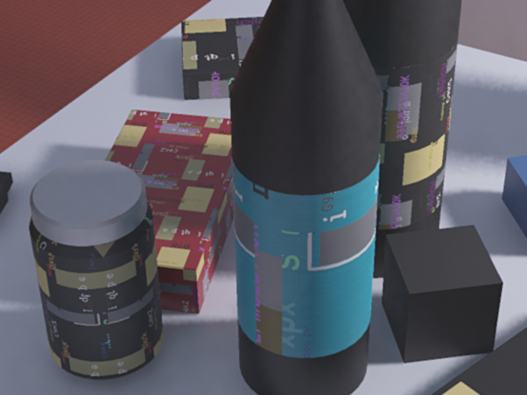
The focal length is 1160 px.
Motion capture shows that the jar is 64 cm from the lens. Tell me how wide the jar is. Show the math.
Depth = 64.0 cm (your figure)
Endpoints: (38, 279), (156, 259)
Size in pixels = √((156 − 38)² + (279 − 259)²) = 120 px
Physical size = depth × size in pixels ÷ focal length = 64.0 × 120 ÷ 1160 = 6.6 cm
